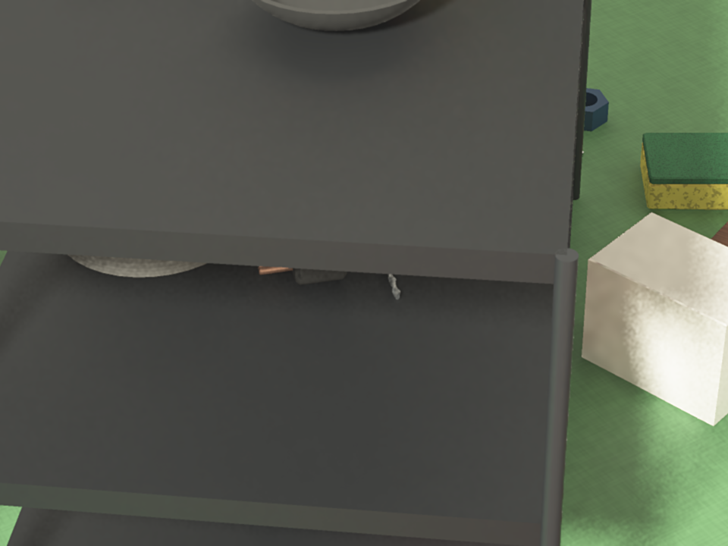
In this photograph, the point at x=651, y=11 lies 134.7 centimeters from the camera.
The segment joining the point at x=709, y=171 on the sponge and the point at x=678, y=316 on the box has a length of 20.1 centimeters.
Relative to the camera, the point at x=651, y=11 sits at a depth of 134.7 centimeters.
